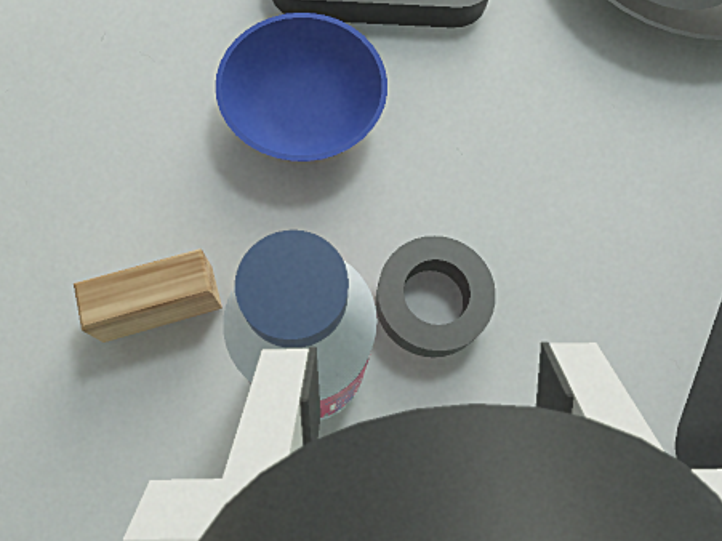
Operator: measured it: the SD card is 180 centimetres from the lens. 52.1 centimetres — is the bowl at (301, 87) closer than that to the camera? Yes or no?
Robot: yes
